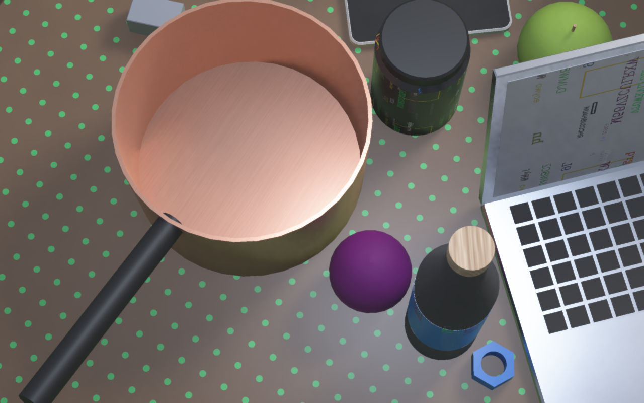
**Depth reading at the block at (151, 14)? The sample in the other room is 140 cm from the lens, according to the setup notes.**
I'd estimate 113.3 cm.

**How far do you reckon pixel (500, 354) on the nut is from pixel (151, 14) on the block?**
The distance is about 41.2 cm.

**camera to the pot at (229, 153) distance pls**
I'd say 111.7 cm.

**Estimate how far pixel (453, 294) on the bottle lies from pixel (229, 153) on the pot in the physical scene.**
Looks like 28.8 cm.

